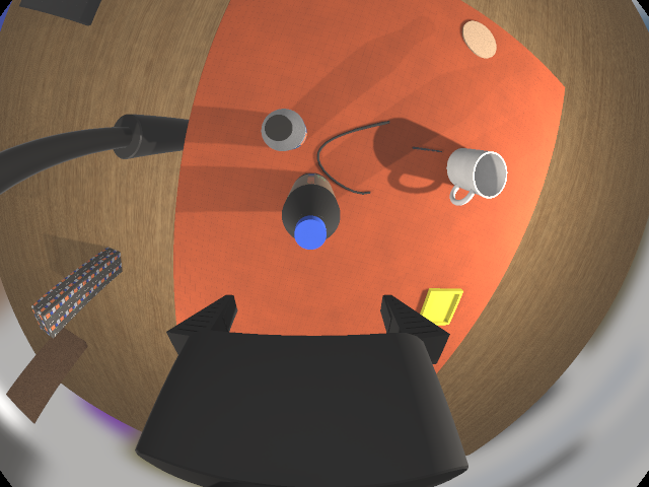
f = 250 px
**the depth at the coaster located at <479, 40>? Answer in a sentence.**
The depth of the coaster located at <479, 40> is 11.6 in.

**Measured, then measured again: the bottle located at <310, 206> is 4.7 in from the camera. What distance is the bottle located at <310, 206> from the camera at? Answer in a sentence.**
The distance between the lens and the bottle located at <310, 206> is 4.7 in.

